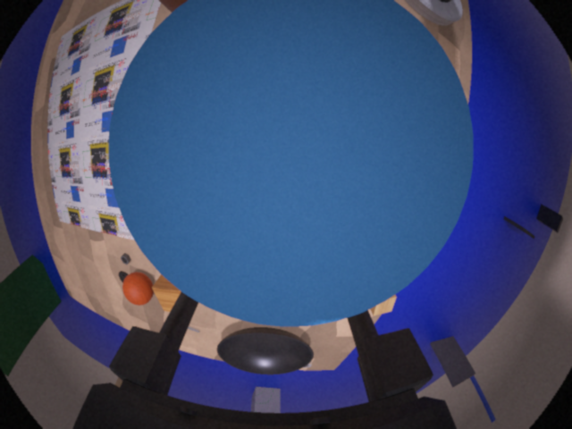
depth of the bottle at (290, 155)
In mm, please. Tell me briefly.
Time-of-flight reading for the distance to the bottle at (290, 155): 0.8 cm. It's 8 mm, as stated.
